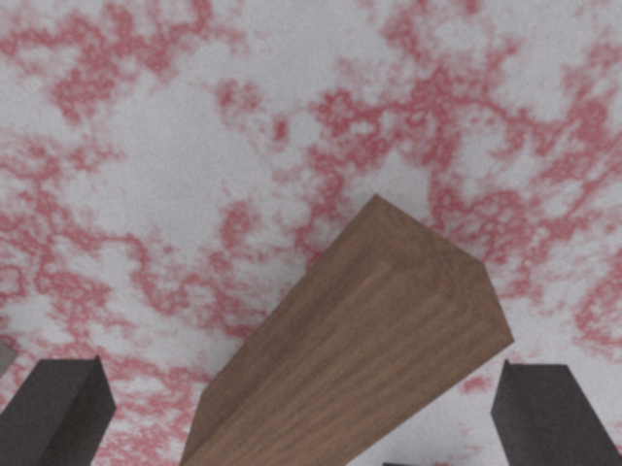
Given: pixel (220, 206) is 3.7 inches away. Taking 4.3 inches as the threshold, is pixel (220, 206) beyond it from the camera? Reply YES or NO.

NO

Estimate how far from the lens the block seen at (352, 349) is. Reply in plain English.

That's 3.3 inches.

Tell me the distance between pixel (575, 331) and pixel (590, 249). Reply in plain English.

0.9 inches

